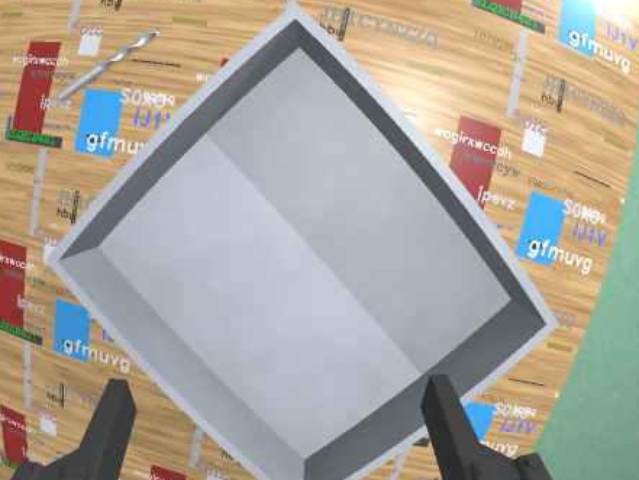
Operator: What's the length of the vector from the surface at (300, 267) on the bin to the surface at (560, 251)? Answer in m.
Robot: 0.178
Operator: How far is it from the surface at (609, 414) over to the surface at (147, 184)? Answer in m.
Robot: 1.459
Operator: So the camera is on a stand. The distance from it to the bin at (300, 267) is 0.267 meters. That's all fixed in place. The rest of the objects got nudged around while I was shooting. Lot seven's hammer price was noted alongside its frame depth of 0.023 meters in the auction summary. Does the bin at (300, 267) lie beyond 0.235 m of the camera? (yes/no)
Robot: yes
